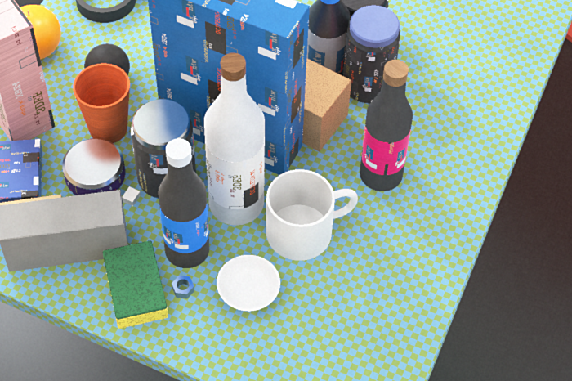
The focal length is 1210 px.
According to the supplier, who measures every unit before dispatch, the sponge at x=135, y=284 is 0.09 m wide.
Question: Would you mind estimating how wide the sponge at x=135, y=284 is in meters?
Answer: 0.09 m

